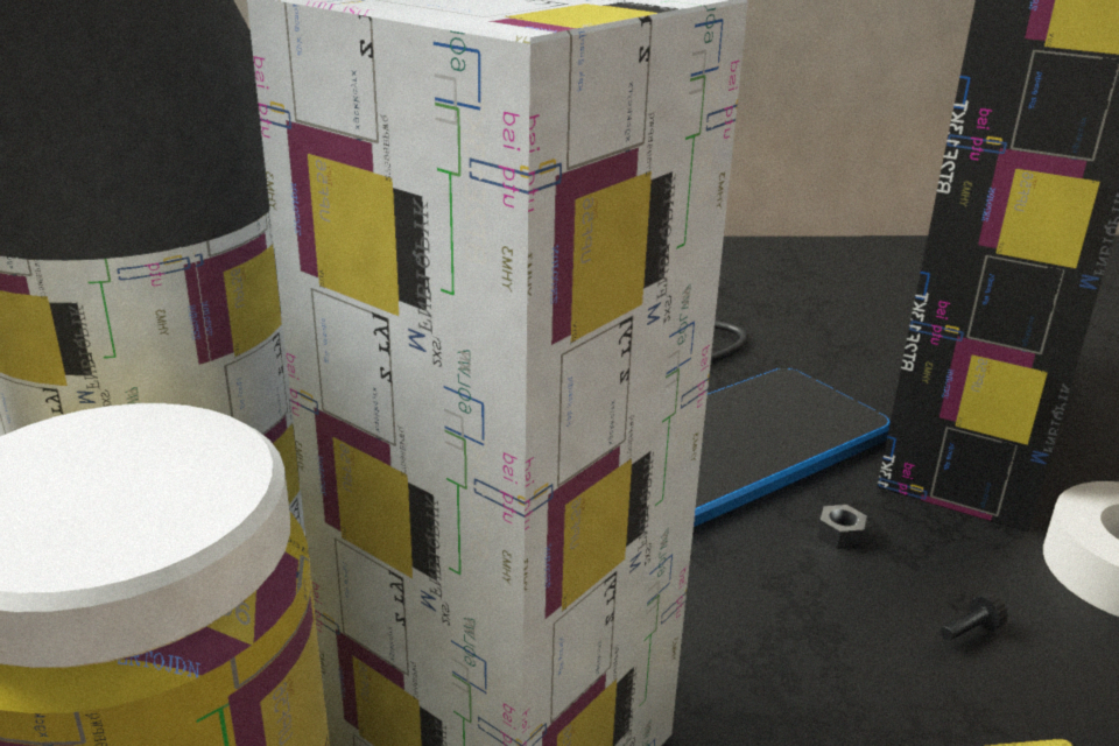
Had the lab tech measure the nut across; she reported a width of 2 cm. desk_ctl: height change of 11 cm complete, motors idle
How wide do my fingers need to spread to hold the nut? 2 cm.
